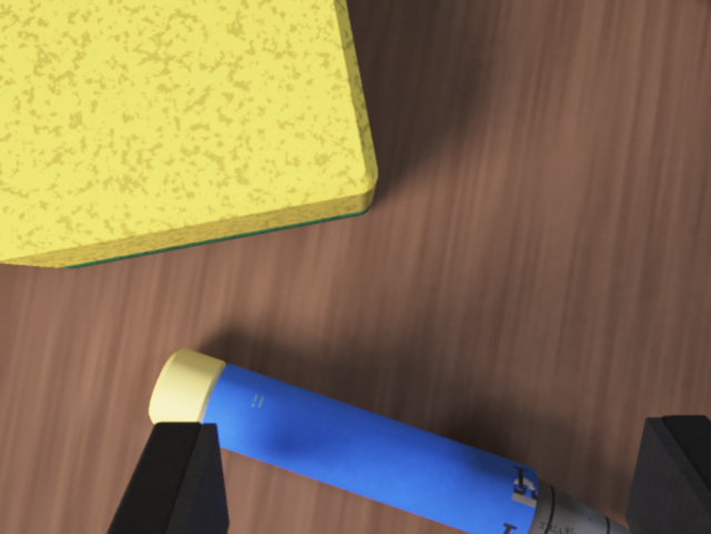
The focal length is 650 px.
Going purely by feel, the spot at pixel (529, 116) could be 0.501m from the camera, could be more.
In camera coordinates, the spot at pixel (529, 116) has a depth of 0.13m.
